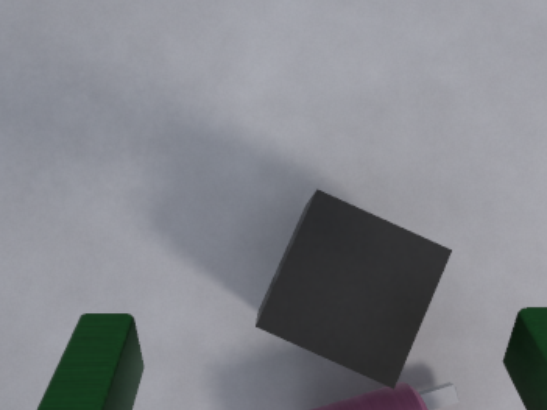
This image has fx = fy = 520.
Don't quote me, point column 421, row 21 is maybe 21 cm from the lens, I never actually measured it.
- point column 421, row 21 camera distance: 20.5 cm
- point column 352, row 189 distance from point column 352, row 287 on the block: 5.7 cm
